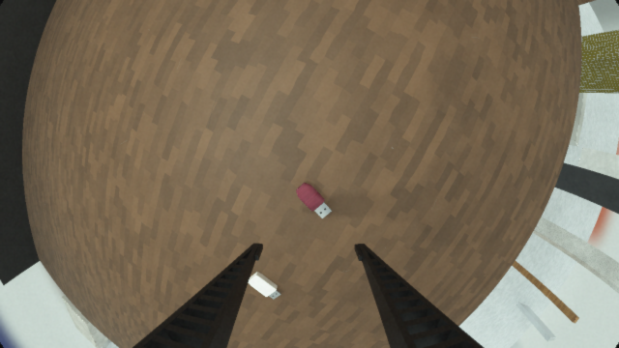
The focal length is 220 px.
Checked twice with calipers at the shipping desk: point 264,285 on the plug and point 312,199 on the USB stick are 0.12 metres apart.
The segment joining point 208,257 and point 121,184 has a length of 0.15 metres.
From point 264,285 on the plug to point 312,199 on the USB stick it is 0.12 metres.
